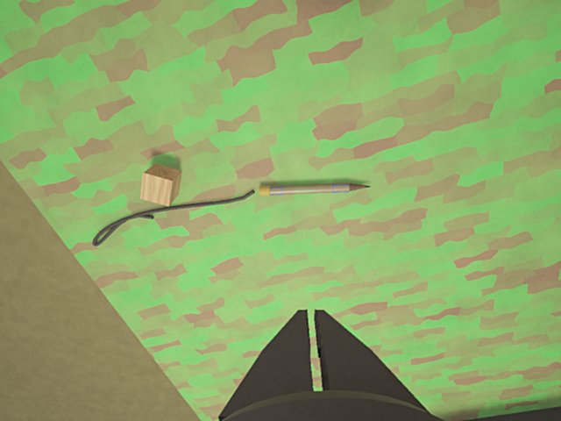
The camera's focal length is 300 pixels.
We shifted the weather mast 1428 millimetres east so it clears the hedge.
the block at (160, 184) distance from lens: 347 millimetres
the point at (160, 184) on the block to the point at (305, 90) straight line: 193 millimetres
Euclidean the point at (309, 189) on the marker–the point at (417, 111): 145 millimetres
